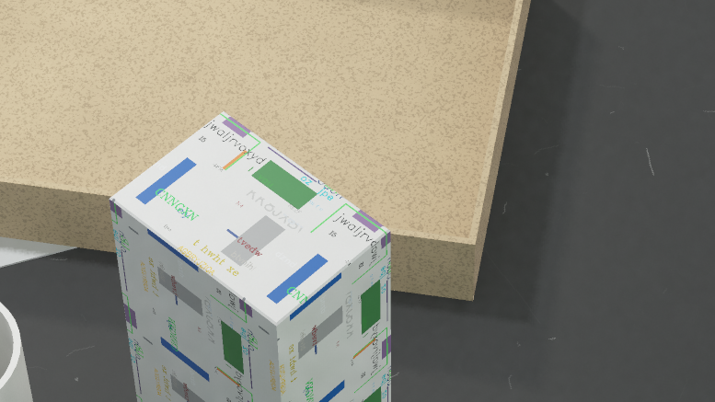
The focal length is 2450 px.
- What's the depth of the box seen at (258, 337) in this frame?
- 94.2 cm.
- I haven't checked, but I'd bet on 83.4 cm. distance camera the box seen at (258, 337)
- 94.2 cm.
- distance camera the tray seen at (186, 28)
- 127.1 cm.
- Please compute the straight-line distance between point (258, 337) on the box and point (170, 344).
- 7.6 cm.
